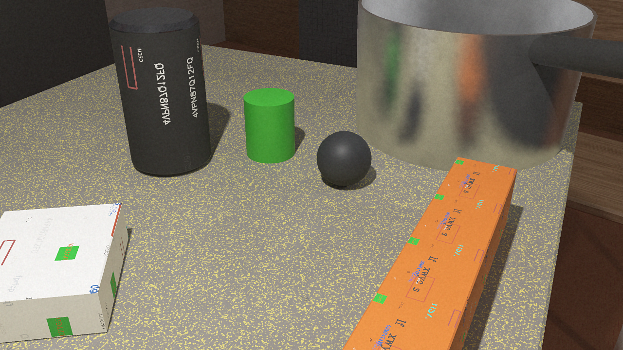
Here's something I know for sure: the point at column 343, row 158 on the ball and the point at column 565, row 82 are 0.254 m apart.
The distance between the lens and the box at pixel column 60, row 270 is 0.413 m.
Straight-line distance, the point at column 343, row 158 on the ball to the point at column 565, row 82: 0.254 m.
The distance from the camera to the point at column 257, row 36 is 5.384 m.
